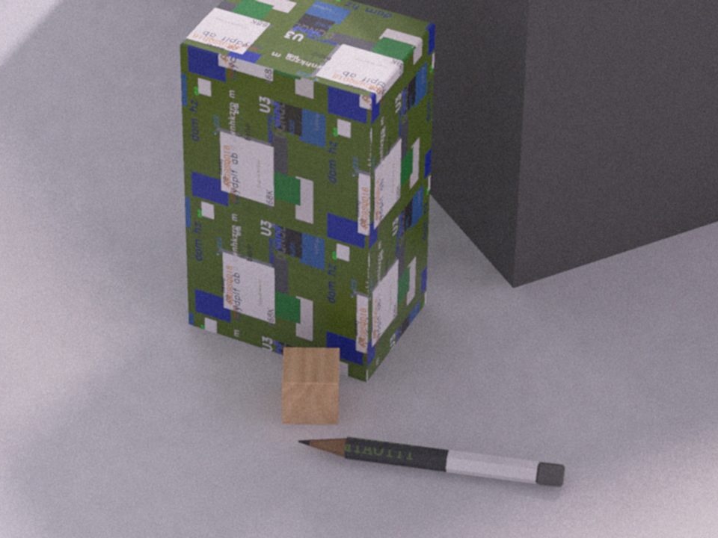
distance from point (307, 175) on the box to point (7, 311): 0.18 m
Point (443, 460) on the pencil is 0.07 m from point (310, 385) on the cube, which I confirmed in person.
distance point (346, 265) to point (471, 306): 0.1 m
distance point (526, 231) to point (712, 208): 0.11 m
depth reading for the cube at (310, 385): 1.36 m
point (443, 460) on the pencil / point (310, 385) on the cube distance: 0.07 m
